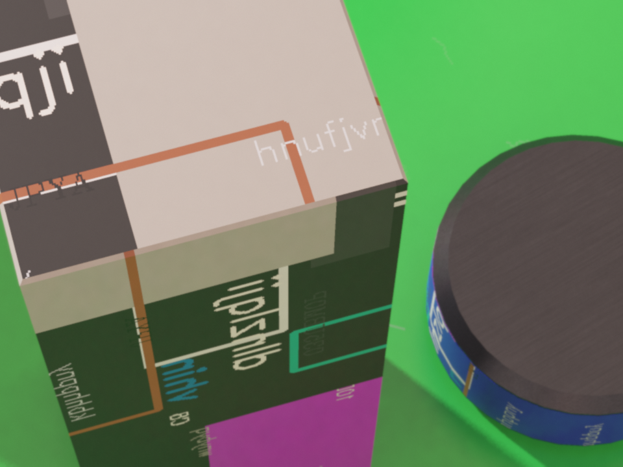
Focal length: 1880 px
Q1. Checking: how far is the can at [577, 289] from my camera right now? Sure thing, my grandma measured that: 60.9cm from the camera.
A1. 60.9cm

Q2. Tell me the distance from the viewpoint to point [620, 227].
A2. about 61.8cm

